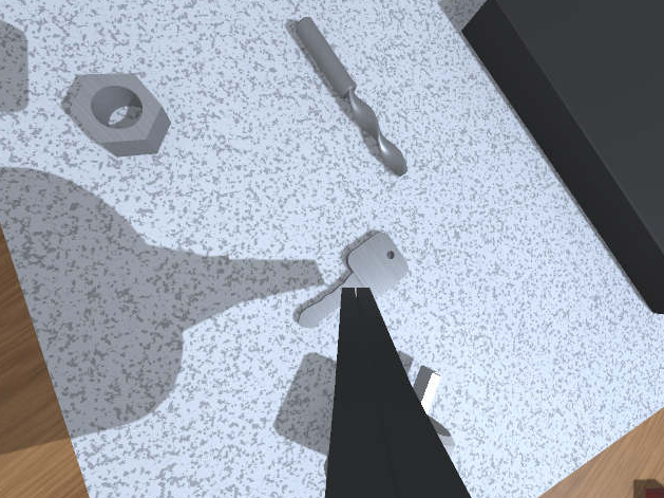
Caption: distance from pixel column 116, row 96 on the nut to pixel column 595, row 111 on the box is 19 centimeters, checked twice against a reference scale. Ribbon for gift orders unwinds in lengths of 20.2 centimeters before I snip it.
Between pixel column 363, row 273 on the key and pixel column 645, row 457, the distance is 17.6 centimeters.
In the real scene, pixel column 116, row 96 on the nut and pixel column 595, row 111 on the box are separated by 19 centimeters, point to point.
